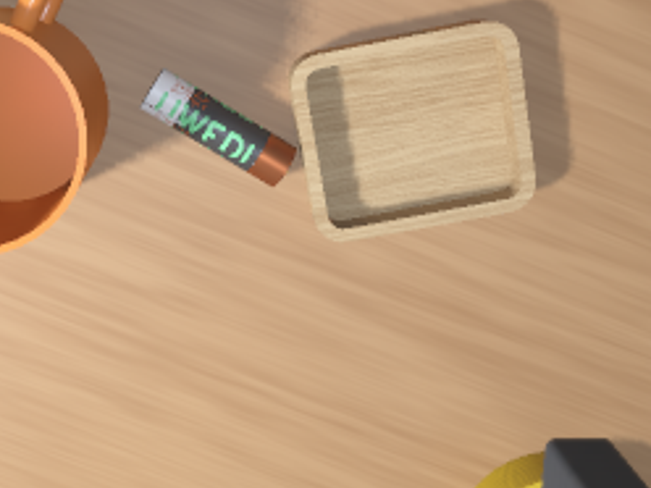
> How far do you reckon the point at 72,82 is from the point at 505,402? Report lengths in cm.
Just about 26.8 cm.
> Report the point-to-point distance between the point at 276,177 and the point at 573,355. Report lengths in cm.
The distance is about 17.3 cm.
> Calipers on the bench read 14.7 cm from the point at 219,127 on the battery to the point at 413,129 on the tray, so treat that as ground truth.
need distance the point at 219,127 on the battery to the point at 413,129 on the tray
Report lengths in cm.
It comes to 14.7 cm.
